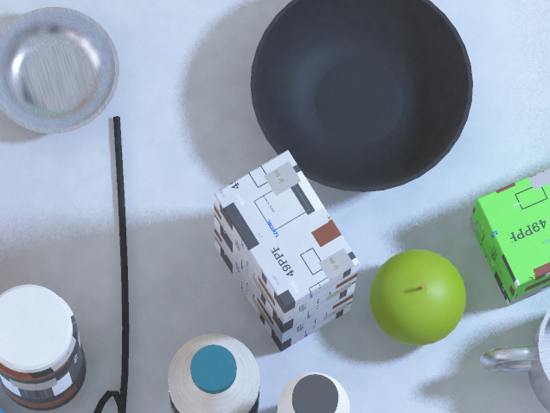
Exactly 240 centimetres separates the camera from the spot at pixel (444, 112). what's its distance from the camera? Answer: 240 centimetres.
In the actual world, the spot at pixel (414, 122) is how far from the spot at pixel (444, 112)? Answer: 3 centimetres.
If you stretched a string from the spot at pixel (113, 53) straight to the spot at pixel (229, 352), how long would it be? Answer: 32 centimetres.
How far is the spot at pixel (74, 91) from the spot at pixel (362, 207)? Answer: 26 centimetres.
